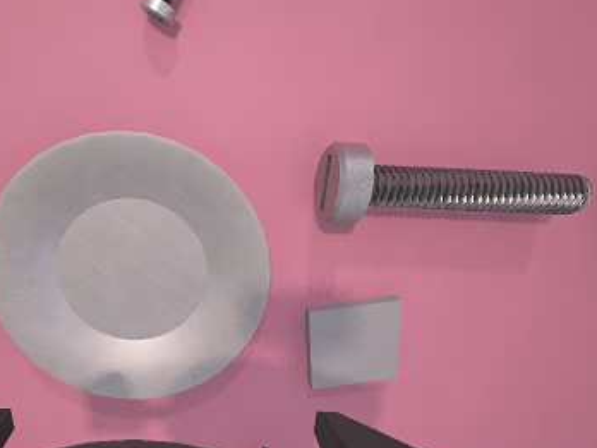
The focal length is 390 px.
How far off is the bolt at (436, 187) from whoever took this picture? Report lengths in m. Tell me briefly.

Depth: 0.206 meters.

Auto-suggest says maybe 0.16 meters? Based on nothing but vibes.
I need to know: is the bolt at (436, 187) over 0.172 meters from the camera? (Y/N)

Y

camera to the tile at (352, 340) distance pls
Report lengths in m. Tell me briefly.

0.238 meters from the camera.

